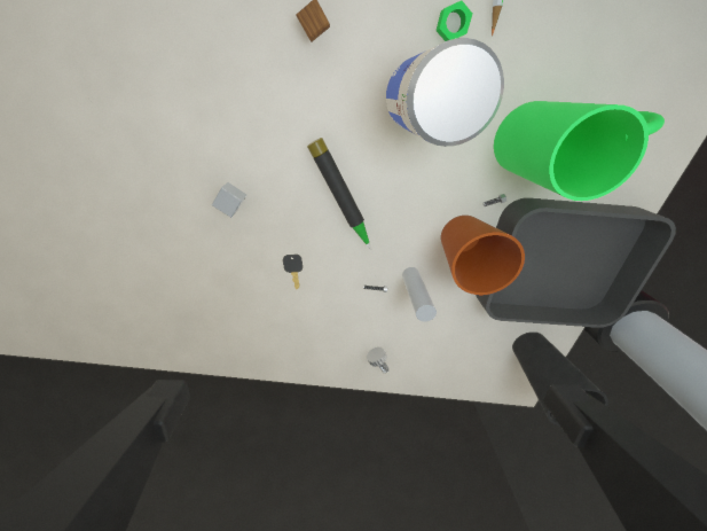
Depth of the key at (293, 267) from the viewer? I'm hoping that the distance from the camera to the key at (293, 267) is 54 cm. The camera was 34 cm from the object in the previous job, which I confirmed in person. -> Estimated at 41.8 cm.
